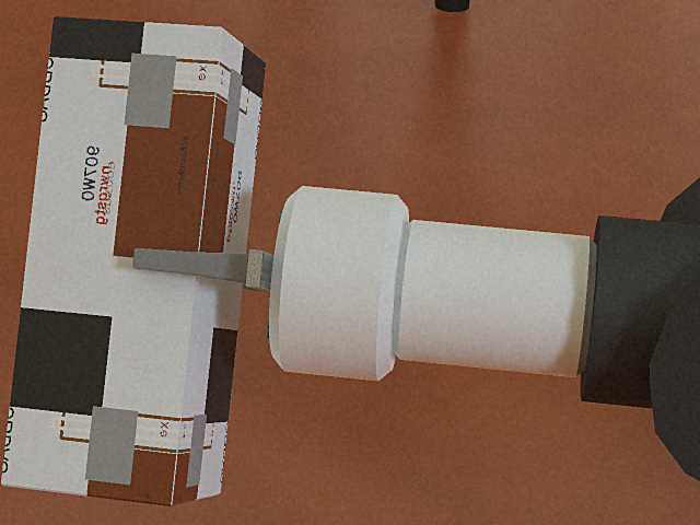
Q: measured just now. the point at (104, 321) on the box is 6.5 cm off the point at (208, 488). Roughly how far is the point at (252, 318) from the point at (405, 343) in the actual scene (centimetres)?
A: It comes to 21.7 cm.
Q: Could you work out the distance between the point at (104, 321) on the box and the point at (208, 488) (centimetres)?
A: The answer is 6.5 cm.
